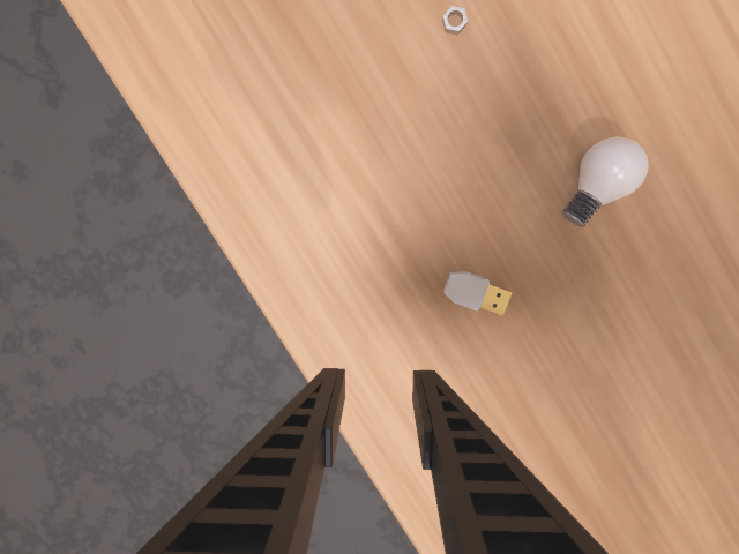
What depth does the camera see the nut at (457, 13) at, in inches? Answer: The camera is 8.3 in from the nut at (457, 13).
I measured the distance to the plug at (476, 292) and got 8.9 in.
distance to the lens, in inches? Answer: That's 8.9 in.
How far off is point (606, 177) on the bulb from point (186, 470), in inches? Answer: 51.8 in
